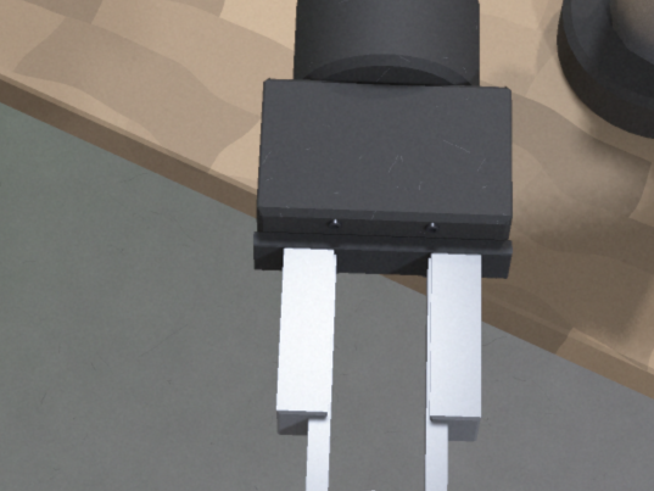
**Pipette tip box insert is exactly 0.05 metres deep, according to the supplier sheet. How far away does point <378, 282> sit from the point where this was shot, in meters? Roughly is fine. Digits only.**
1.76

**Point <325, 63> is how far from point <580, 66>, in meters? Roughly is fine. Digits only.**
0.34

